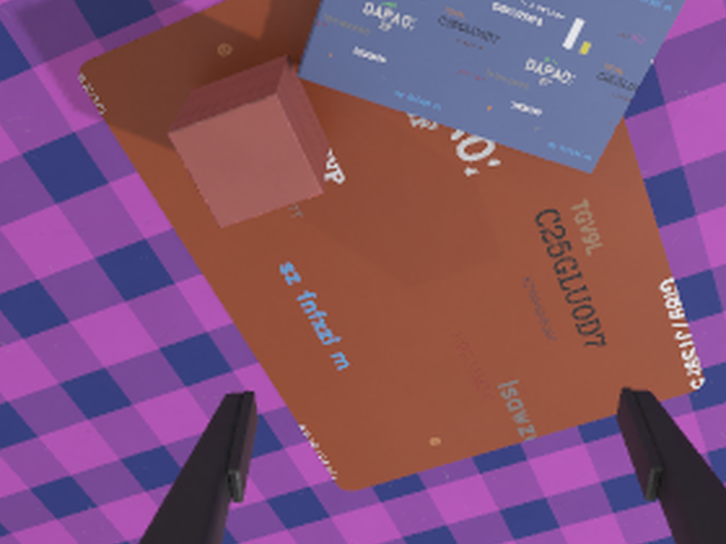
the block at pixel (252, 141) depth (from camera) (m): 0.28
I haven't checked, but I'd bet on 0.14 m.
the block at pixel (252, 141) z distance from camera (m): 0.28
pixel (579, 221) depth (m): 0.348
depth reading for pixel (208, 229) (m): 0.354
